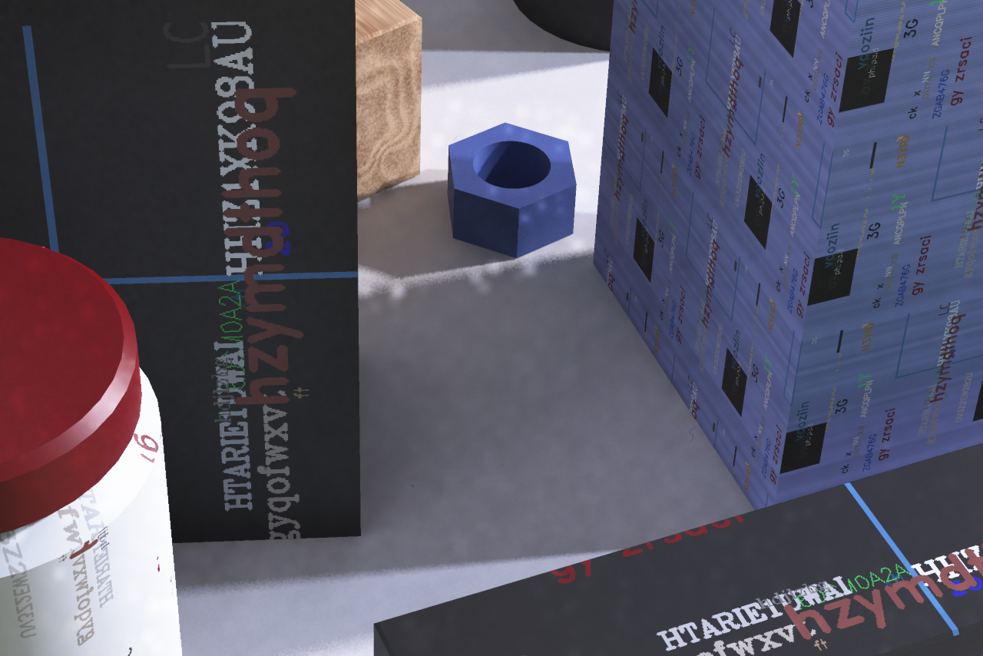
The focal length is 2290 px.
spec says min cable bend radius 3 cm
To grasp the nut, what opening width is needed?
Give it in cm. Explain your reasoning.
Distance from the camera: about 59.6 cm
Endpoints: (448, 190), (575, 190)
Size in pixels = 575 - 448 = 127 px
True size = distance from the camera * size in pixels / focal length = 59.6 * 127 / 2290 = 3.3 cm
